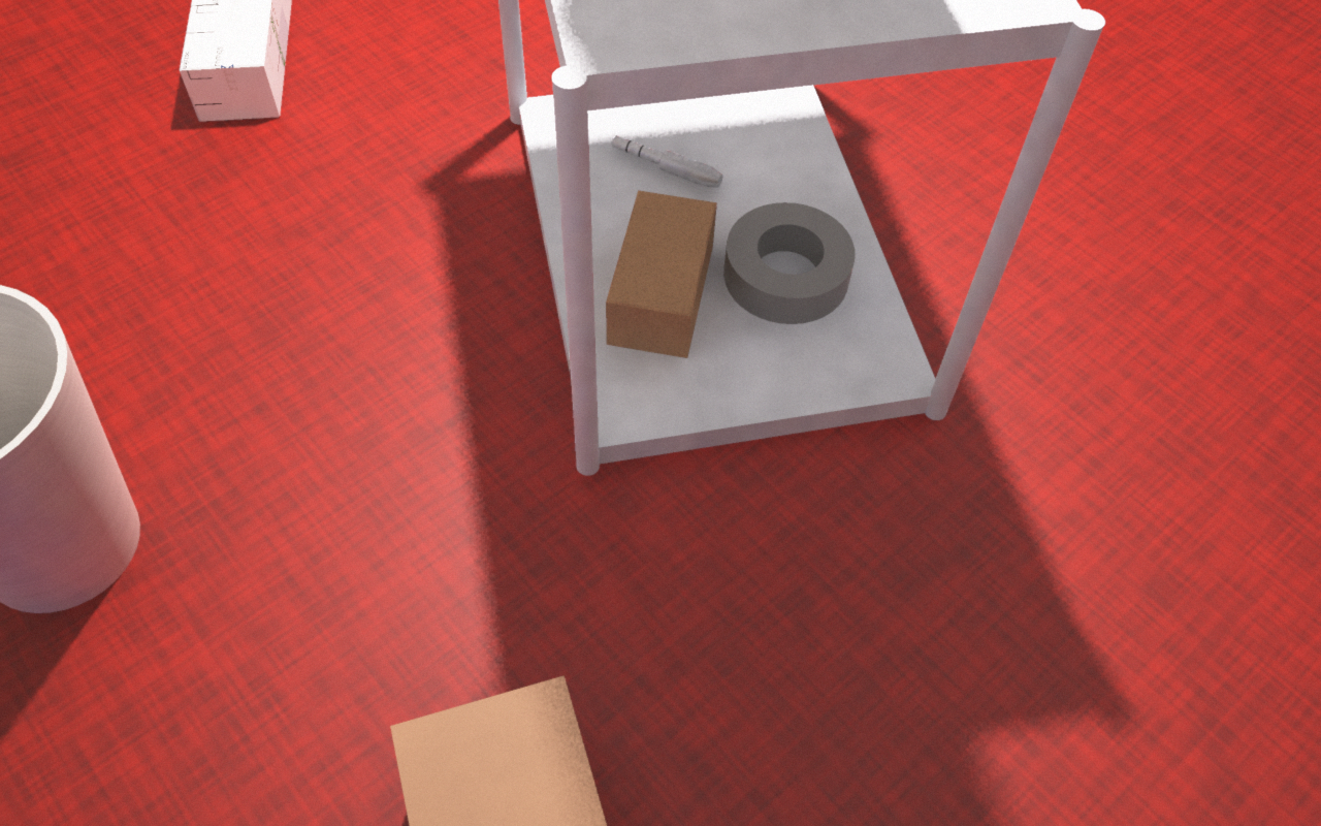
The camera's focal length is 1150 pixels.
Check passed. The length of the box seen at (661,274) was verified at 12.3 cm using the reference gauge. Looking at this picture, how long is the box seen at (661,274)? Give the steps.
True size ≈ 12.3 cm (as stated)
There's nothing to calculate: the length is 12.3 cm.
